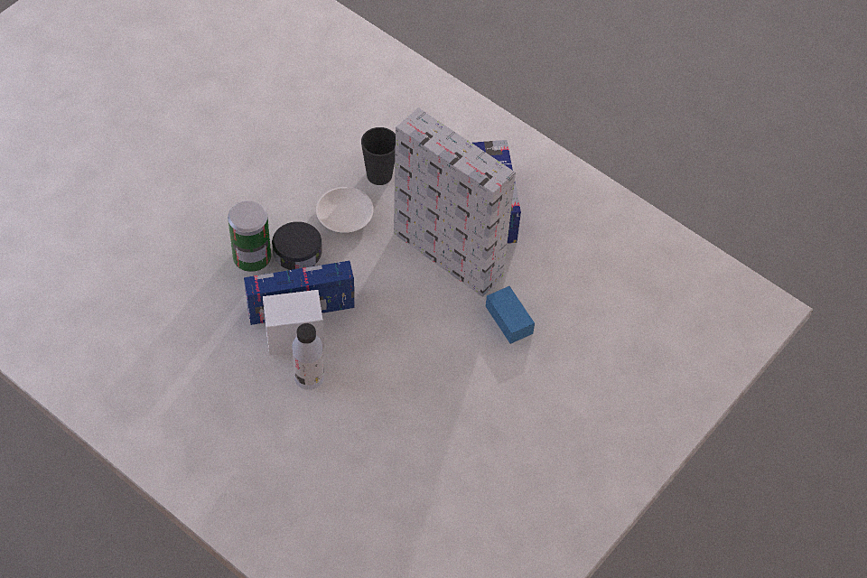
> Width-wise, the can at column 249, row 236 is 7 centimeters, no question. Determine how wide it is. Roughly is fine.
According to the information above, 7 centimeters.
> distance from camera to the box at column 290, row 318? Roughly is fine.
The camera is 272 centimeters from the box at column 290, row 318.
